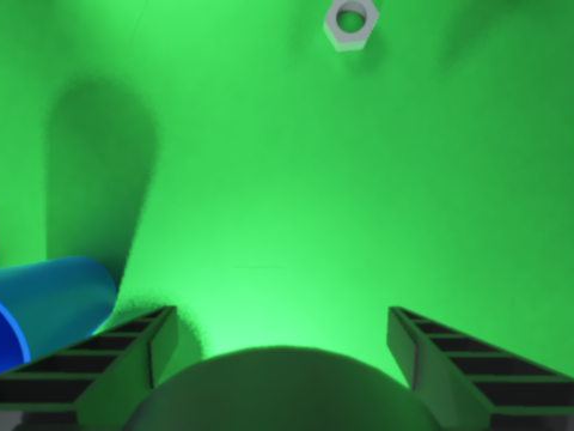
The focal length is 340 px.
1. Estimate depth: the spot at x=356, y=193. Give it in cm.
21.3 centimeters
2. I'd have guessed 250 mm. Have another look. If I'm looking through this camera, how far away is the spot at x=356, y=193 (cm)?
21.3 centimeters
